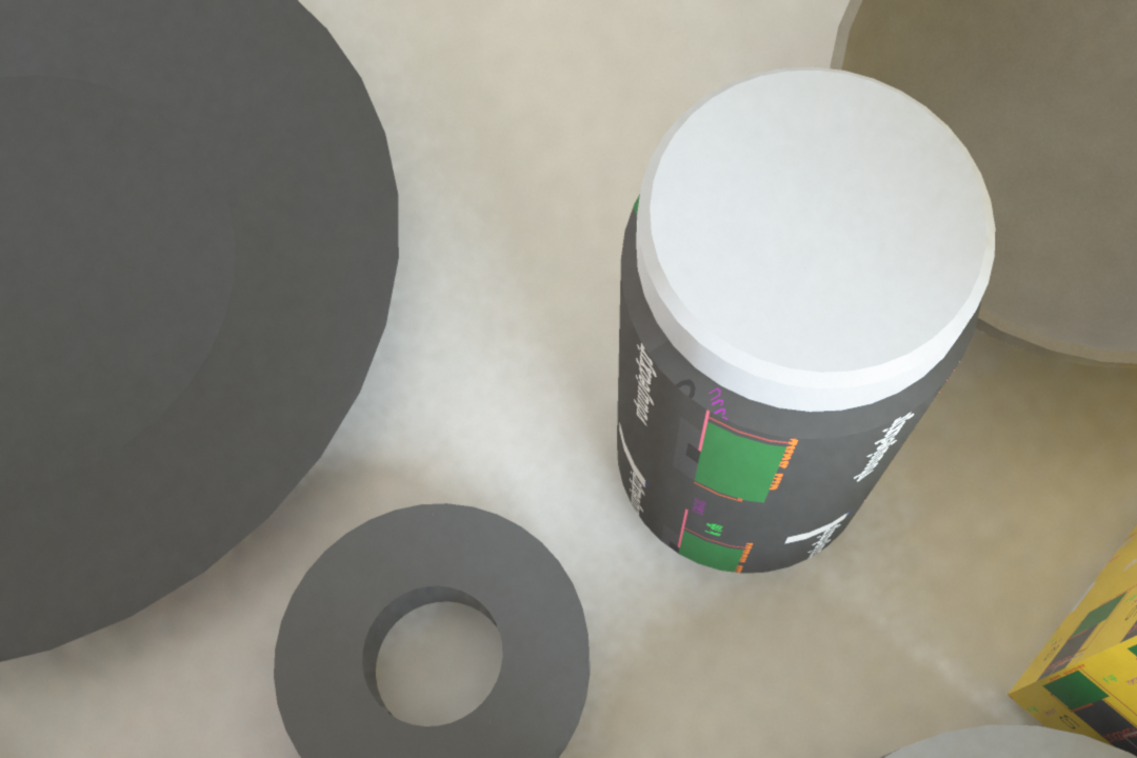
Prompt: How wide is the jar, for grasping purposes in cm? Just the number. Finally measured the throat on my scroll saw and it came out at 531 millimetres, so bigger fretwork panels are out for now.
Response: 6.1

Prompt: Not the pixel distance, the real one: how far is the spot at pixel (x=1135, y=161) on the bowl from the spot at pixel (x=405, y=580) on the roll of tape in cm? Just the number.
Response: 23.3

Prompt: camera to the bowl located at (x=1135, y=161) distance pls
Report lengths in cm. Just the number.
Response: 37.7

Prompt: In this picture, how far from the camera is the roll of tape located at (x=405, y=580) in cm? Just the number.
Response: 31

